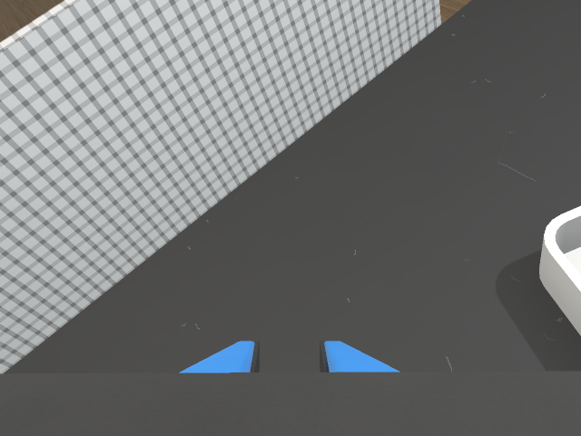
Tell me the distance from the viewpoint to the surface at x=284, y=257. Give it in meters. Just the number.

0.493

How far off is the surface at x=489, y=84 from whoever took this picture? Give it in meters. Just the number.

0.546

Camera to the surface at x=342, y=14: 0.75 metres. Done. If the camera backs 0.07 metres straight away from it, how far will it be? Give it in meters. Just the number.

0.82

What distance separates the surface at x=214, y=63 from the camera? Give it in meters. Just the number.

0.668

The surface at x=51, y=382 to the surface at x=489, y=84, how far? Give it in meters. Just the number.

0.558

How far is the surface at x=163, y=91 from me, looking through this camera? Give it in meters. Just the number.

0.646

